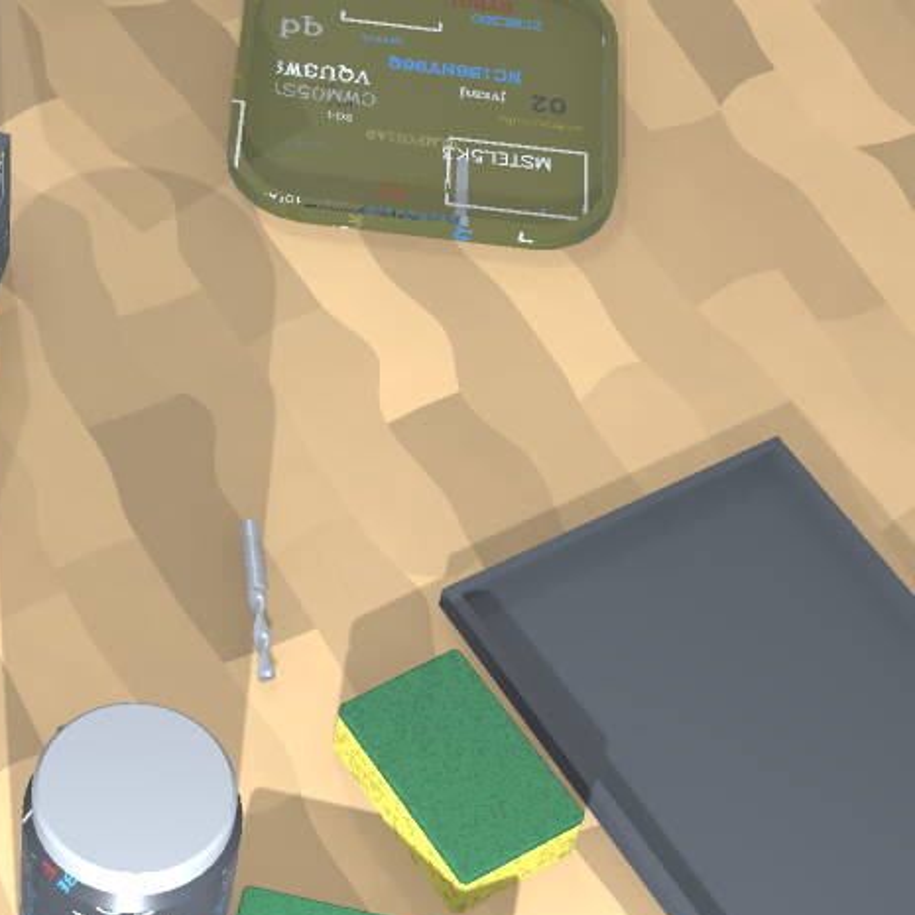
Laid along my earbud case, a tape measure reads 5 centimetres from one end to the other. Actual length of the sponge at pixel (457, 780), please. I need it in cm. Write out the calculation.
Distance: about 113.8 cm
Opposite edges: (387, 681), (526, 874)
Span in the image = sqrt((526 - 387)^2 + (874 - 681)^2) = 238 px
Focal length: about 2670 px
Physical span = distance * span in the image / focal length = 113.8 * 238 / 2670 = 10.1 cm
